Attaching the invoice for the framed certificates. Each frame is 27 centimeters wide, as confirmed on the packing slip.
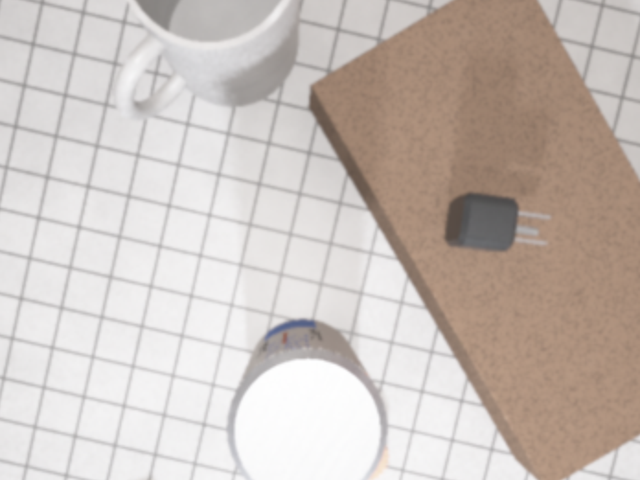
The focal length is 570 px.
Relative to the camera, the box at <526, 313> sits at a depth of 30.7 centimeters.
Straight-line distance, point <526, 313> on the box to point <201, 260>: 18.8 centimeters.
